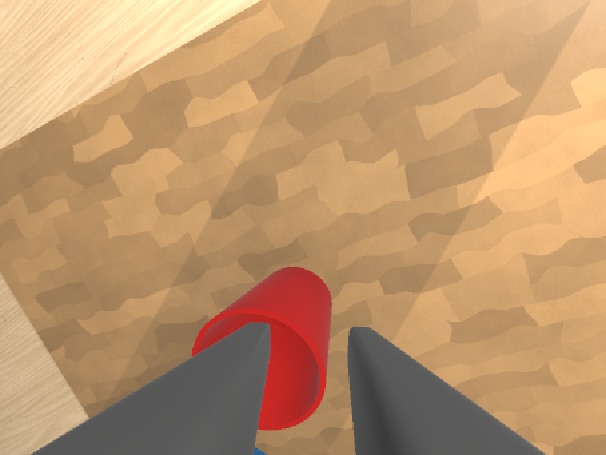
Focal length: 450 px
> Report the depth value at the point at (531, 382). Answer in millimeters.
The depth of the point at (531, 382) is 288 mm.
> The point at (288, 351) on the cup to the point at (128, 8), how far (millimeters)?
A straight line from the point at (288, 351) on the cup to the point at (128, 8) would be 239 mm long.
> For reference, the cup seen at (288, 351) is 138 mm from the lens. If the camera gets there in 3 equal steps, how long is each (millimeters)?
That would be 46 mm.
